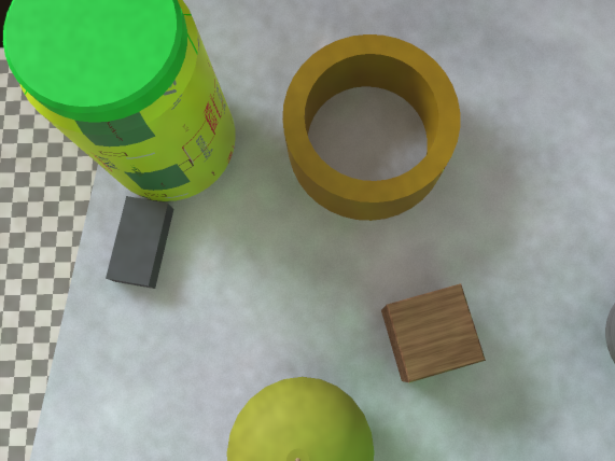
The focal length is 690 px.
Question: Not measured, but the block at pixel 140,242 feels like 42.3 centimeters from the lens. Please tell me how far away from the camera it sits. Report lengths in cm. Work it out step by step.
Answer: Physical size ≈ 5.0 cm
Opposite edges: (130, 284), (150, 200)
Apparent size = sqrt((150 - 130)^2 + (284 - 200)^2) = 86 px
Distance from the camera = focal length * physical size / apparent size = 690 * 5.0 / 86 = 40.1 cm
